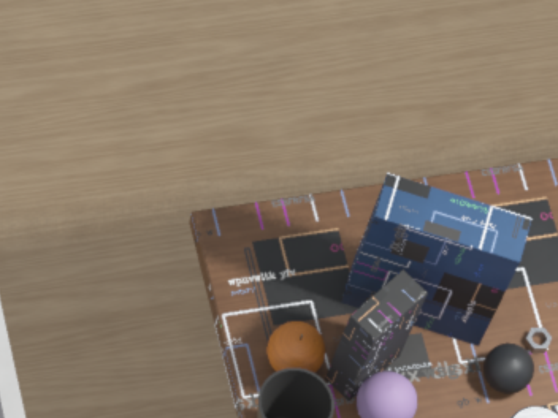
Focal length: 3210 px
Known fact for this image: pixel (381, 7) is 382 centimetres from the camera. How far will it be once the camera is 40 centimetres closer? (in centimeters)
342 centimetres
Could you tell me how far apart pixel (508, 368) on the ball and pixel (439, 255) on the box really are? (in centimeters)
14 centimetres
